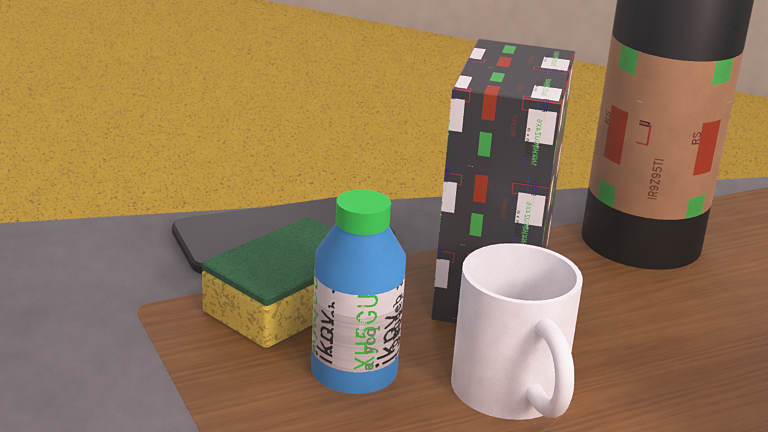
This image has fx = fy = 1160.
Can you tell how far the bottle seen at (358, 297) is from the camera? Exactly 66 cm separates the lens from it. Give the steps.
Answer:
Distance from the camera ≈ 66.0 cm (from the question)
No estimate is needed, so the answer is 66.0 cm.
